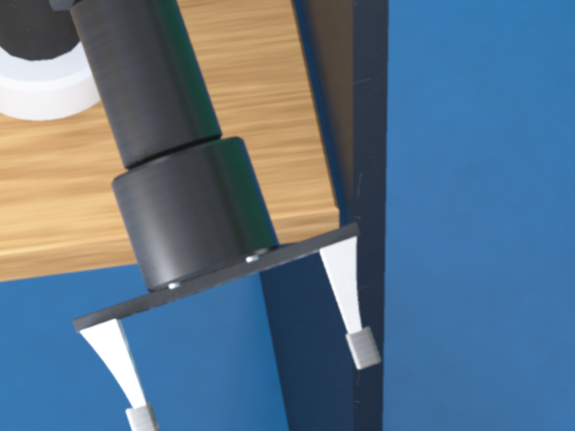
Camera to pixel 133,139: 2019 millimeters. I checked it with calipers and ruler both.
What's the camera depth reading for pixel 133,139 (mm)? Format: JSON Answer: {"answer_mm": 2019}
